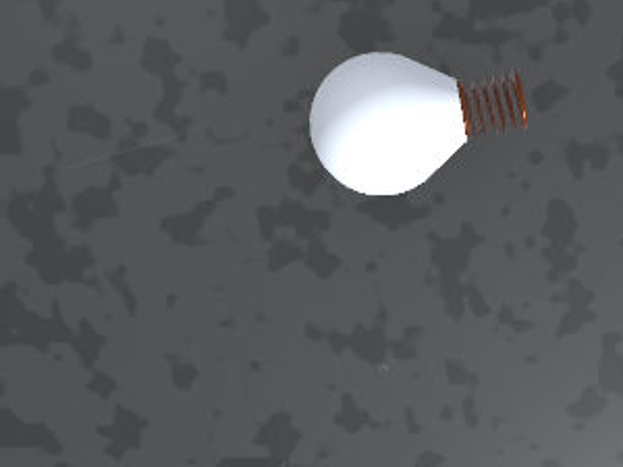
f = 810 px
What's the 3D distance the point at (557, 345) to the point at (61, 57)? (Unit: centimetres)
12.2 centimeters
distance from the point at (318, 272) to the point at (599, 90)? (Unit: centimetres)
7.2 centimeters
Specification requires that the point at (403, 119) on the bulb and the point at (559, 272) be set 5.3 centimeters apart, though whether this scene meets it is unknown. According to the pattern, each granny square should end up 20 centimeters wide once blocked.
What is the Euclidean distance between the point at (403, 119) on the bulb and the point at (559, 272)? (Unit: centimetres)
5.4 centimeters
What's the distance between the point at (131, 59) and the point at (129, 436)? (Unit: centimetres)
8.5 centimeters
